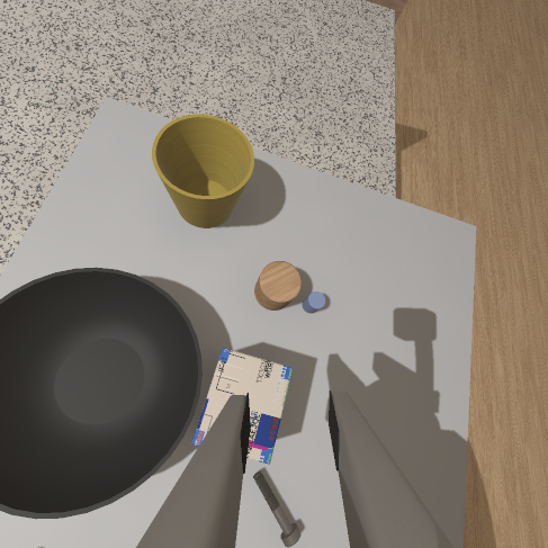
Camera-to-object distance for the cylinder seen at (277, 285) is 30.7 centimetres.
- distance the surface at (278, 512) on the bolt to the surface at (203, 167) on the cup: 31.8 centimetres
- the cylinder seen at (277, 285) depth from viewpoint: 30.7 centimetres
